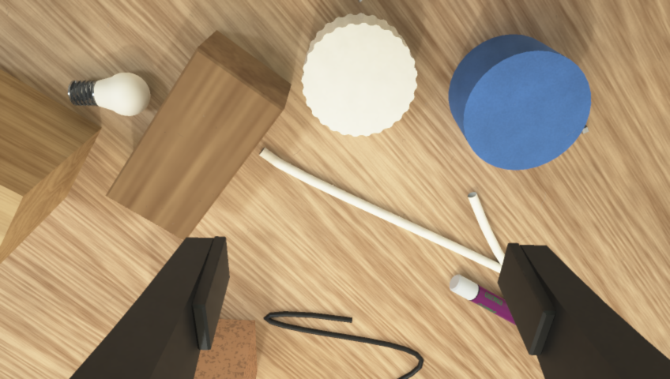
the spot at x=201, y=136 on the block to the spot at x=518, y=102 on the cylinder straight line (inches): 5.3
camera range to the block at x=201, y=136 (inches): 8.2
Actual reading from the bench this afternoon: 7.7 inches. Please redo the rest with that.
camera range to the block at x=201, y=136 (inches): 7.7
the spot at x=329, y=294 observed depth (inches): 11
